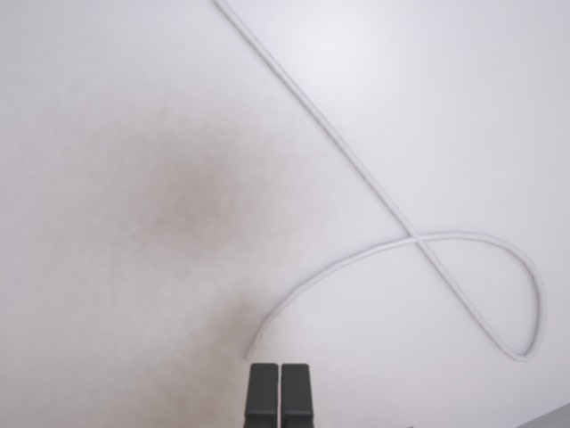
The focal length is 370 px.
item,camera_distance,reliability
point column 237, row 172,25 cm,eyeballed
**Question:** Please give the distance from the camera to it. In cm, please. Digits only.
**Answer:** 19

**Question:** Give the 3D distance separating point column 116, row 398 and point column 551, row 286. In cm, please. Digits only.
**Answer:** 27

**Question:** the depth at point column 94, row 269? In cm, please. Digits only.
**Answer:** 20

